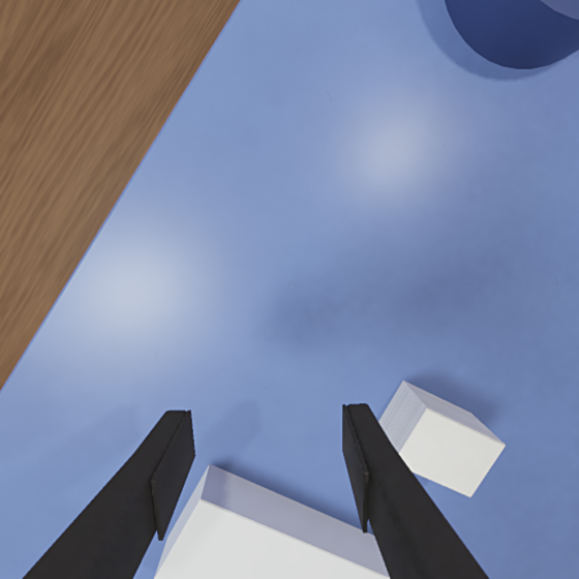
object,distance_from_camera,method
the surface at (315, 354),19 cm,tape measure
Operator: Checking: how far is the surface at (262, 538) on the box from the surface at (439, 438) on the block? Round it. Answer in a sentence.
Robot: As the crow flies, the surface at (262, 538) on the box to the surface at (439, 438) on the block is 11 cm.
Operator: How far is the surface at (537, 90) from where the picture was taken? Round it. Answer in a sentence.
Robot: Measured from the camera, the surface at (537, 90) is 17 cm away.
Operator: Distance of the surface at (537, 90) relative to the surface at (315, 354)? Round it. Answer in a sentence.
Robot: The 3D distance between the surface at (315, 354) and the surface at (537, 90) comes to 18 cm.
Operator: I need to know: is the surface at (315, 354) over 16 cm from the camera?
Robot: yep
